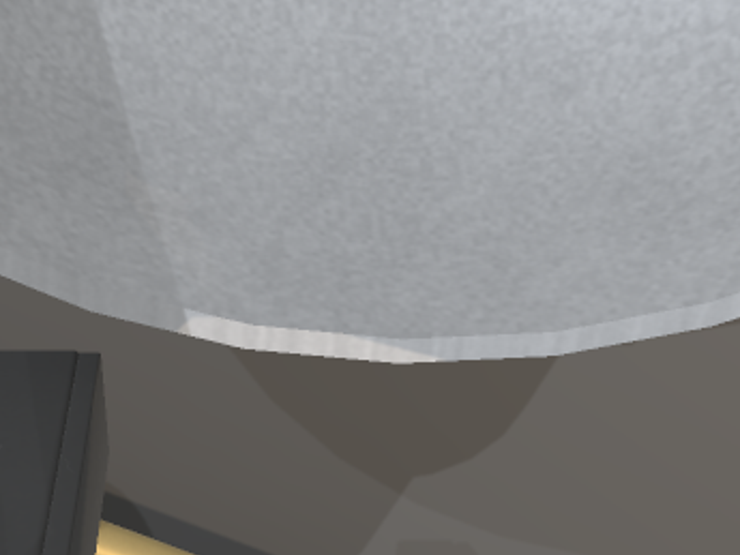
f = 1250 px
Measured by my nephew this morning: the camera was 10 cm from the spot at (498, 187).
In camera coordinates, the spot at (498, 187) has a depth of 10 cm.
